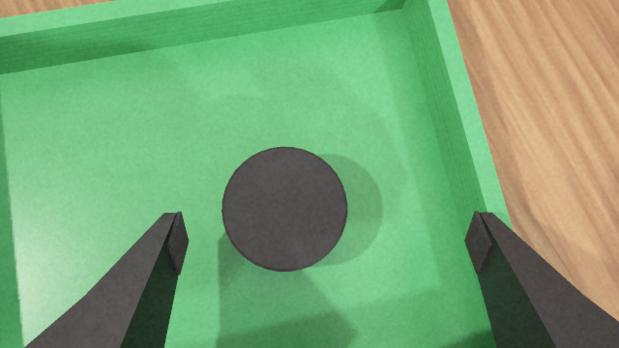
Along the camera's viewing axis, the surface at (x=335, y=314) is 7 inches out.
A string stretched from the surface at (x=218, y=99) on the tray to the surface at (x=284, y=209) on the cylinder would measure 2 inches.
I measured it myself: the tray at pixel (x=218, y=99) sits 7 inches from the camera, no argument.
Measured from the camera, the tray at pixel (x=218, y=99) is 7 inches away.
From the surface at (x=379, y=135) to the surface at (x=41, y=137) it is 5 inches.
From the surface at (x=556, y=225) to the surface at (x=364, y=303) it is 3 inches.
